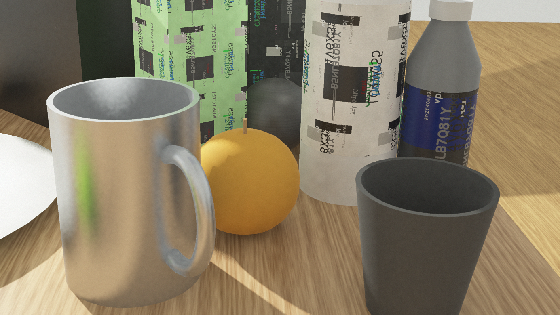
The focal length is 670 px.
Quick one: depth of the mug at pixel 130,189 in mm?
It's 353 millimeters away.
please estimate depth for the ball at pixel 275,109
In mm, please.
That's 560 millimeters.
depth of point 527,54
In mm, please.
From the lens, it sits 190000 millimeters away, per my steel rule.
I think there's been a mix-up: it looks like 4232 millimeters, not 190000 millimeters.
